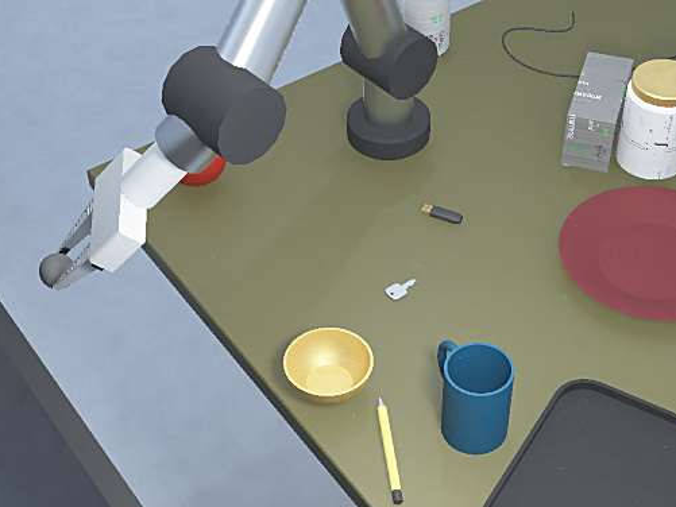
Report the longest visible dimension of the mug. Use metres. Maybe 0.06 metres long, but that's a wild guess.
about 0.11 metres

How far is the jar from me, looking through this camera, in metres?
about 1.52 metres

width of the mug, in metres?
about 0.07 metres

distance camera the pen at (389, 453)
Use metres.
about 1.31 metres

